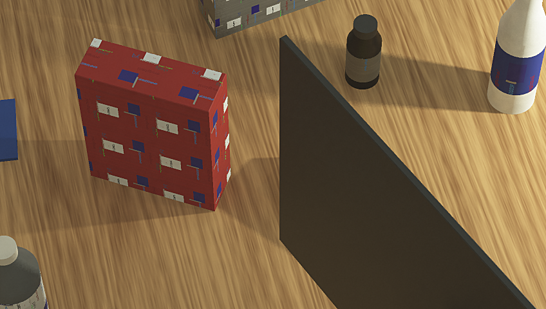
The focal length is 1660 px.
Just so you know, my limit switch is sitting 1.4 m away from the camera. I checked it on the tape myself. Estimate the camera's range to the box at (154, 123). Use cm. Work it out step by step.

Actual span ~ 18.3 cm
Opposite edges: (79, 104), (228, 144)
Span in the image = sqrt((228 - 79)**2 + (144 - 104)**2) = 154 px
Distance from the camera = focal length * actual span / span in the image = 1660 * 18.3 / 154 = 197.3 cm
